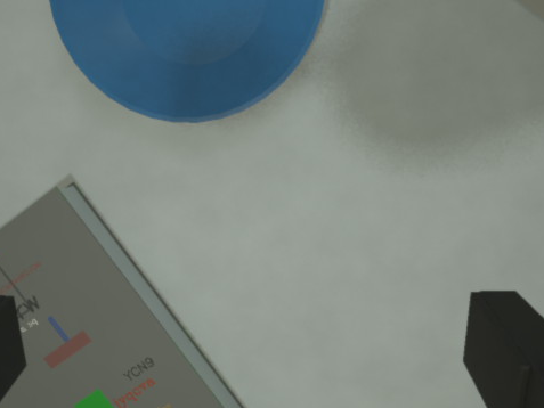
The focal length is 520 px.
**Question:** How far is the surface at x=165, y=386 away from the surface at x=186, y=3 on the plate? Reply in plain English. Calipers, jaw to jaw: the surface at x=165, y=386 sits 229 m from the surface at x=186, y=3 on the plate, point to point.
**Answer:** I think there's been a mix-up: it looks like 229 mm, not 229 m.

